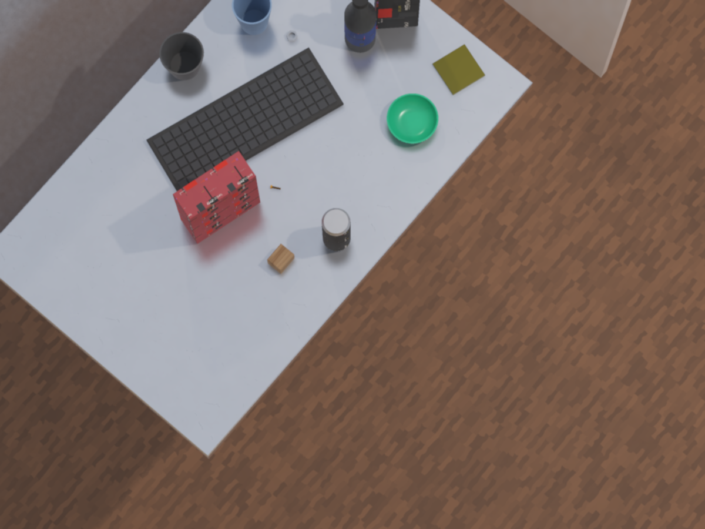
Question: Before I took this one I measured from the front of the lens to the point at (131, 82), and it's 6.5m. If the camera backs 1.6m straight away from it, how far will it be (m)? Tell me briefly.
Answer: Going by the figure you gave, it's 8.1m.

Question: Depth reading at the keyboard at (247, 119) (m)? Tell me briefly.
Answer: 5.62m.

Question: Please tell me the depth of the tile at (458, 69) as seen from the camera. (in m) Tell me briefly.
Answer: The camera is 5.65m from the tile at (458, 69).

